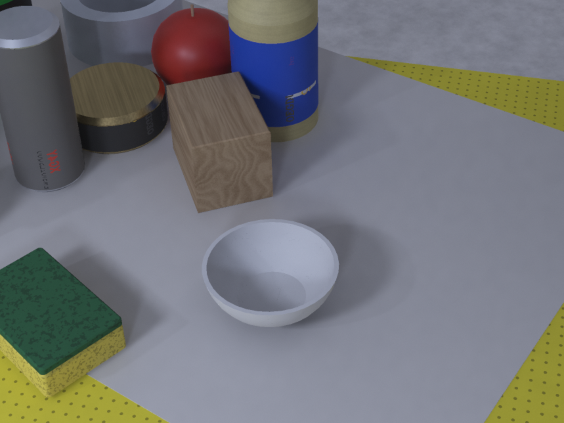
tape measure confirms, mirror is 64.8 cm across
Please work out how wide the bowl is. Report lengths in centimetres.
8.7 cm
